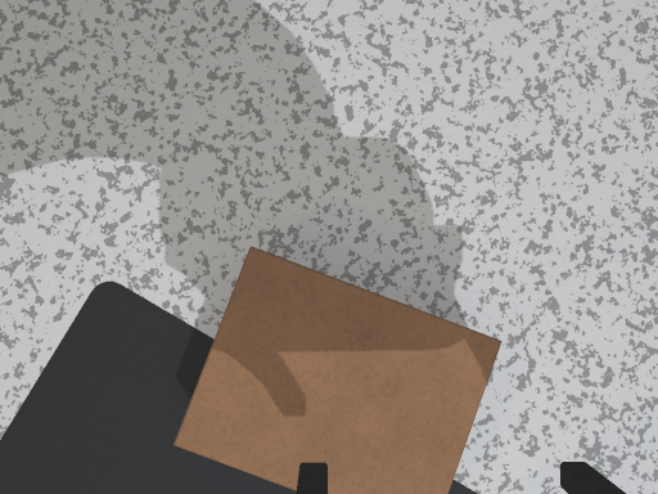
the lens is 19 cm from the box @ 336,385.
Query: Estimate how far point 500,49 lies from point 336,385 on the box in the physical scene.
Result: 18.7 cm
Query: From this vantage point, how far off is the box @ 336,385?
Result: 19 cm
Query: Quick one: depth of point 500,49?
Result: 24.3 cm
